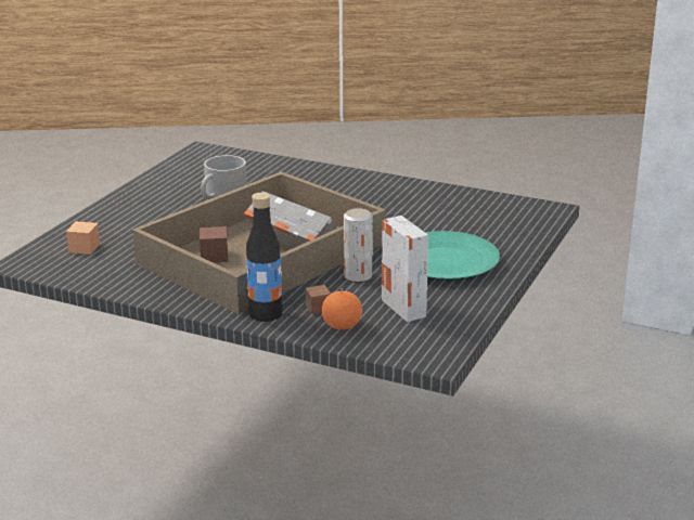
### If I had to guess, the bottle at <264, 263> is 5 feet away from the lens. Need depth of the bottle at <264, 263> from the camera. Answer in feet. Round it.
7

